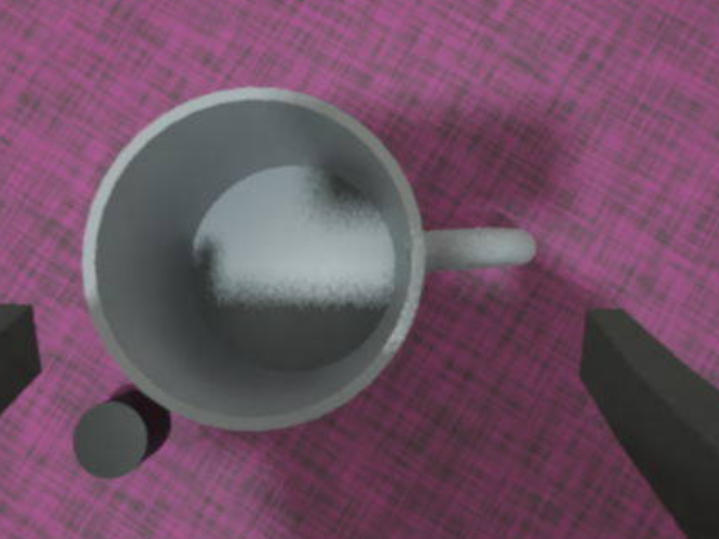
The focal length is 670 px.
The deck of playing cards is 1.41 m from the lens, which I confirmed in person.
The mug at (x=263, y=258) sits 0.25 m from the camera.
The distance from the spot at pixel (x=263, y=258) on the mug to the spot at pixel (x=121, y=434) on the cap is 0.08 m.
